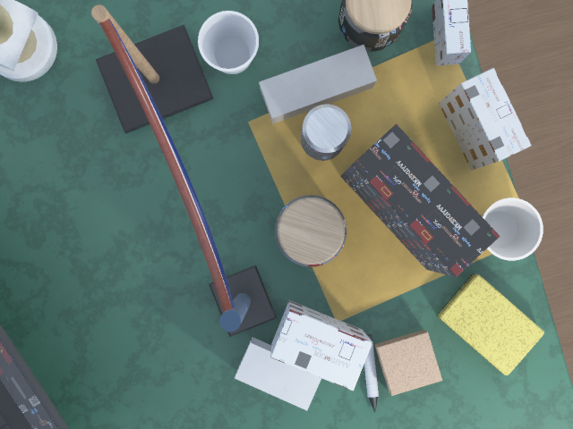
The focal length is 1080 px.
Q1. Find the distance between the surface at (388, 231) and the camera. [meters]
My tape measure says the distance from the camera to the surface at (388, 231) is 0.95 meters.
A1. 0.95 meters

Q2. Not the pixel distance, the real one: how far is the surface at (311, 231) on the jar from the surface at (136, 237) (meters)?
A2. 0.18 meters

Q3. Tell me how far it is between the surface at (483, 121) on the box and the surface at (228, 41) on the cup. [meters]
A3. 0.25 meters

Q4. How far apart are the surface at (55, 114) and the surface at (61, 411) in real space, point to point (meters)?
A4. 0.26 meters

